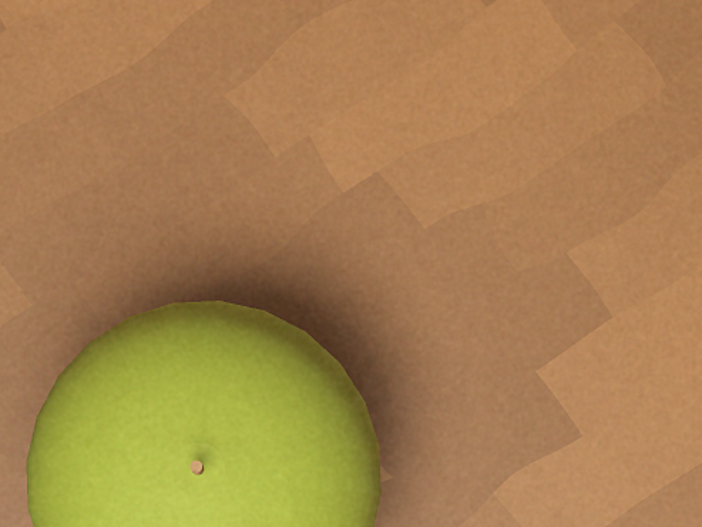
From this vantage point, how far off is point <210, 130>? Approx. 71.1 cm.
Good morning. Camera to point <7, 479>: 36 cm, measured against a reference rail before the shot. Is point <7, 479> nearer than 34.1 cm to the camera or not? Nope.
